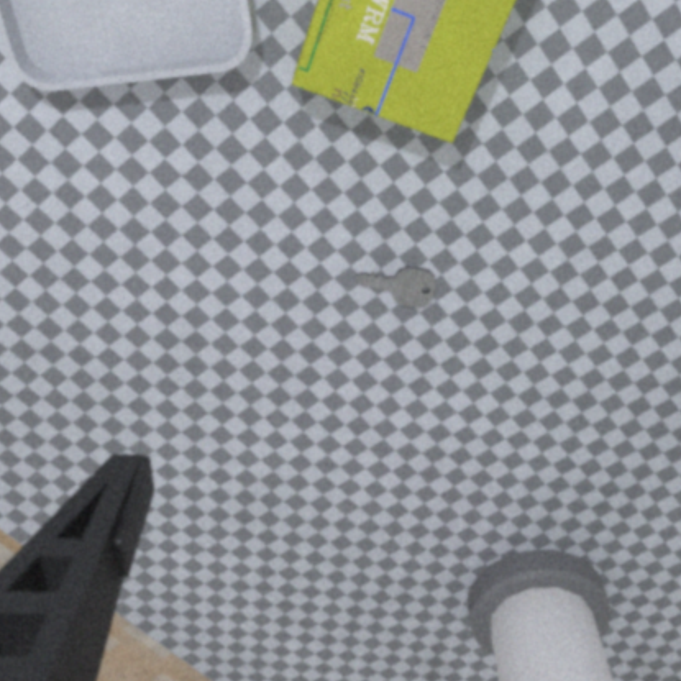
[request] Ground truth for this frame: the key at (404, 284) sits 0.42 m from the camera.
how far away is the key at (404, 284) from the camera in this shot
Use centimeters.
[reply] 42 centimeters
